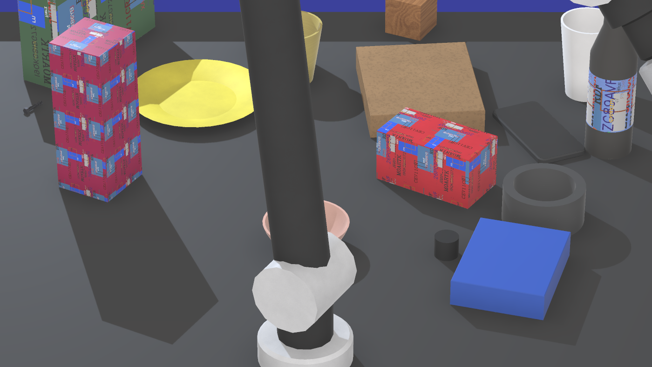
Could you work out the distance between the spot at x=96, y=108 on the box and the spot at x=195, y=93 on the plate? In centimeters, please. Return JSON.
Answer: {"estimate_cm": 31}
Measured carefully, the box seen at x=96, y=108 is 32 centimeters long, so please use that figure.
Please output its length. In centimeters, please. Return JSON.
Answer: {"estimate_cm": 32}
